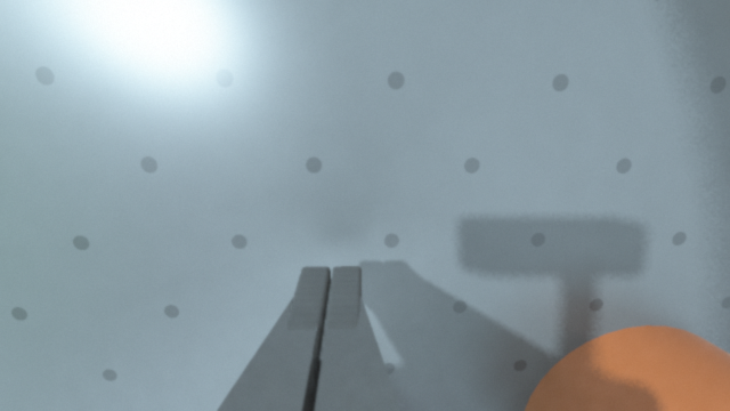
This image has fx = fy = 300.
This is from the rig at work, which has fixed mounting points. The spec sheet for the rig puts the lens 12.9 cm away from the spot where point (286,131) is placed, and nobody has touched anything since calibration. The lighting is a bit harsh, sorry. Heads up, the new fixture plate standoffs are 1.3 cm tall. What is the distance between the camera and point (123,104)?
Around 12.4 cm.
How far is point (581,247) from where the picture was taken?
Around 14.6 cm.
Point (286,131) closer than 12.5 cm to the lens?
No.
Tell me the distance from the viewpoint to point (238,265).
Around 14.2 cm.
